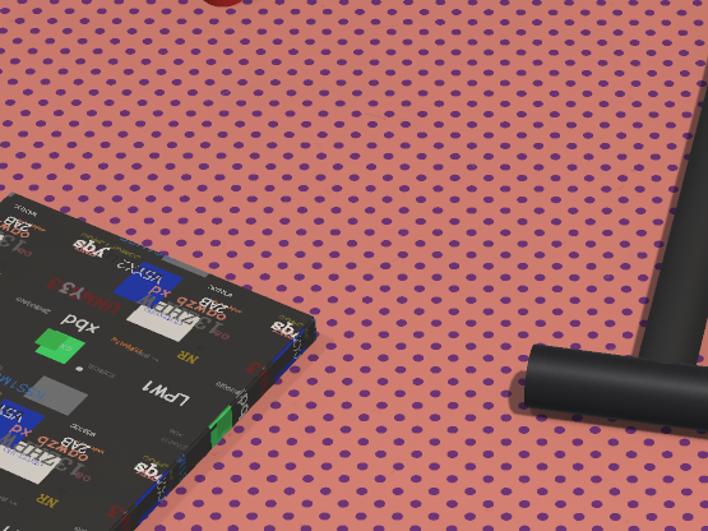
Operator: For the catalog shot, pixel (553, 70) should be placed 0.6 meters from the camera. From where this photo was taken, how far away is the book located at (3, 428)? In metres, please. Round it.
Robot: ~2 meters.
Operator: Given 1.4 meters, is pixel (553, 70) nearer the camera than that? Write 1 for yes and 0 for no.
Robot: 0
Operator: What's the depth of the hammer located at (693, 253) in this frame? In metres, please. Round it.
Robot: ~2.1 meters.
